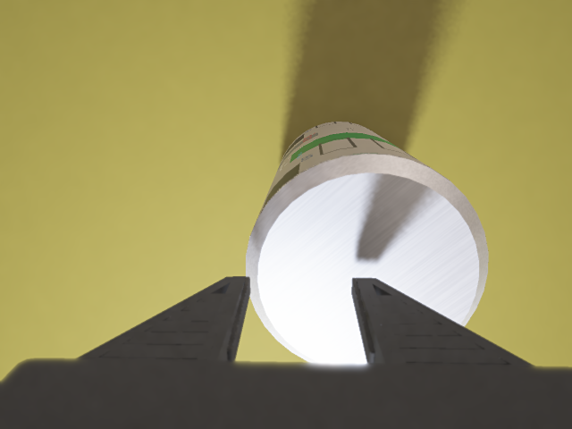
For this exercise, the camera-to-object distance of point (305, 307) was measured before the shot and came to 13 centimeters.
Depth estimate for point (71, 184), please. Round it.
28 centimeters

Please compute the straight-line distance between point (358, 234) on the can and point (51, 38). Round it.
25 centimeters

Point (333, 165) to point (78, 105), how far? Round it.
22 centimeters

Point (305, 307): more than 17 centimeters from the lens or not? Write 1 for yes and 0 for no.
0

